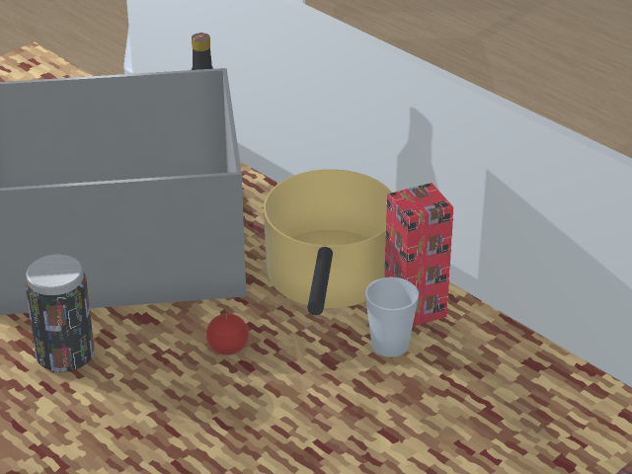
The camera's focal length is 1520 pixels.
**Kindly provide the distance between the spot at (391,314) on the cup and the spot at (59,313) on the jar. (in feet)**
1.5

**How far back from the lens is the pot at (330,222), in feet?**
7.8

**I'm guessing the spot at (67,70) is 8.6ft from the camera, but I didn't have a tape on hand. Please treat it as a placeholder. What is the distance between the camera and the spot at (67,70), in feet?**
9.2

